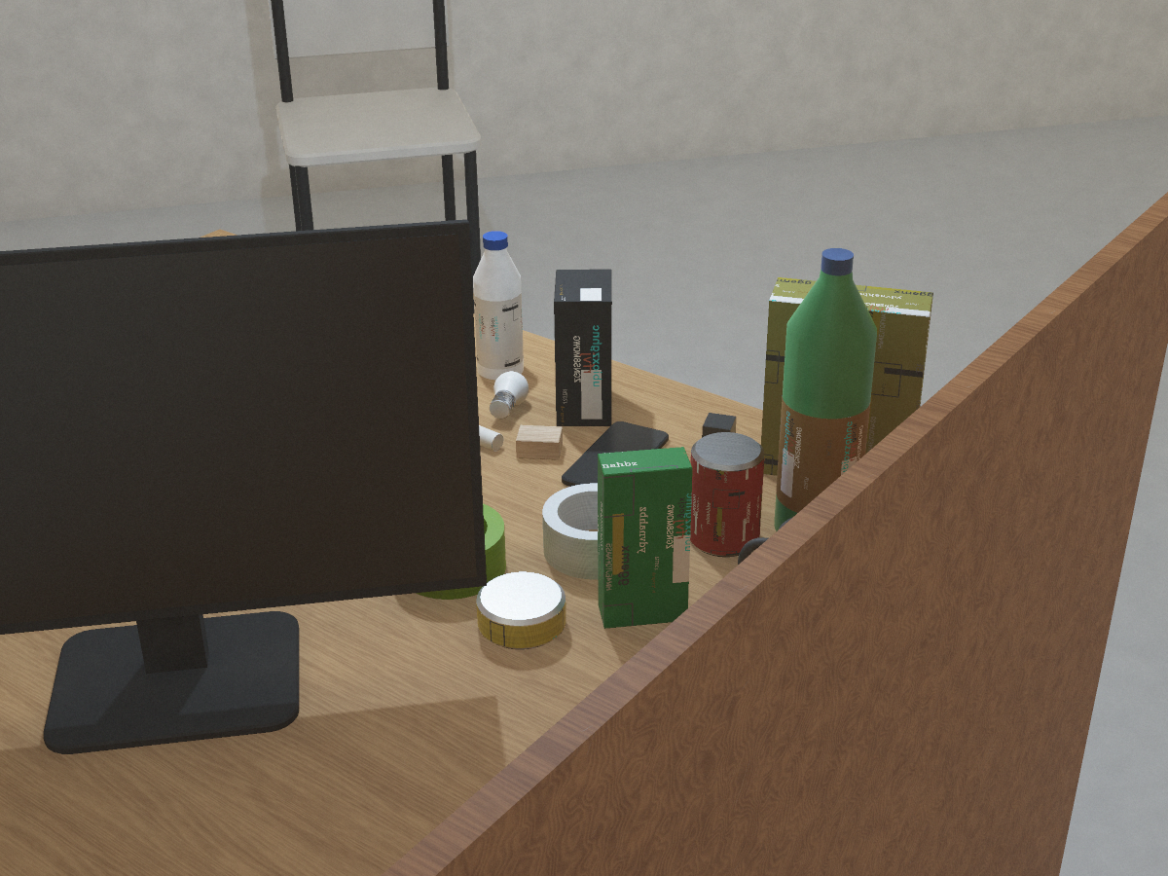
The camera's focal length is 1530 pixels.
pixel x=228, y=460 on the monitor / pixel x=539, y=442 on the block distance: 51 cm.
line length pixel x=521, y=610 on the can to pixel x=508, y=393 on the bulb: 43 cm.
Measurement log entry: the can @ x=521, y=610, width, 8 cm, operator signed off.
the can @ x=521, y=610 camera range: 140 cm.
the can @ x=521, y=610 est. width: 8 cm.
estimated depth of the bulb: 176 cm.
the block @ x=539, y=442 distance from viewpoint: 168 cm.
